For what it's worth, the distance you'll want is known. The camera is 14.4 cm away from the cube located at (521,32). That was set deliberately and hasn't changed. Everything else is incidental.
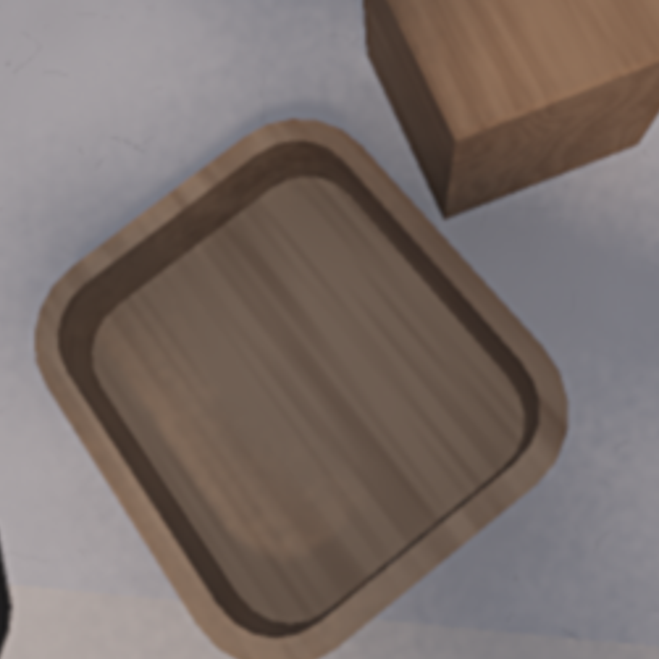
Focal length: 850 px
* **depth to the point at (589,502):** 17.2 cm
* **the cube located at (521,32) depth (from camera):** 14.4 cm
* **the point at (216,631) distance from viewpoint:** 15 cm
